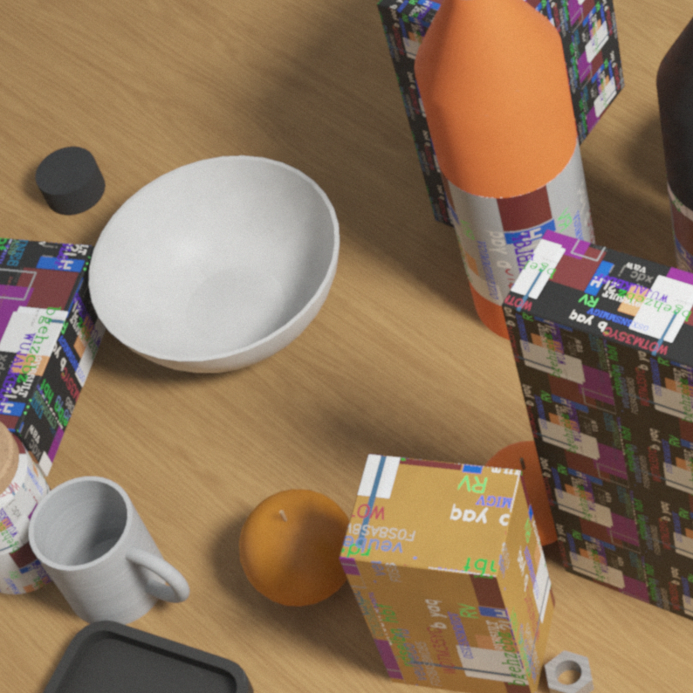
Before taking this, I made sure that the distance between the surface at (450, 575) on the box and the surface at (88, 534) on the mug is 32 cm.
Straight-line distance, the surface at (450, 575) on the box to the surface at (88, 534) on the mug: 32 cm.
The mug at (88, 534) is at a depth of 128.4 cm.
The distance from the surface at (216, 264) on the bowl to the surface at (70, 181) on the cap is 14 cm.
